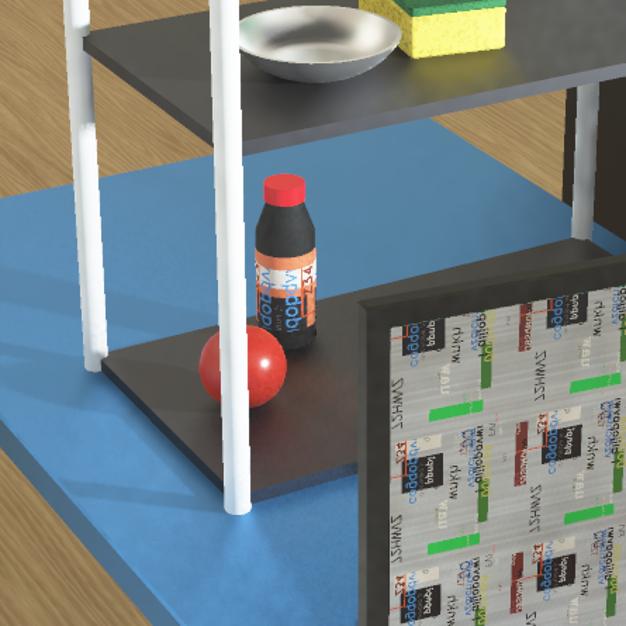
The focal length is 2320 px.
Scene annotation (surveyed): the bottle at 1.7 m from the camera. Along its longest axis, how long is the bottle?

around 0.13 m

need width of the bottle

around 0.04 m

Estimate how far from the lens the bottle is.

1.7 m

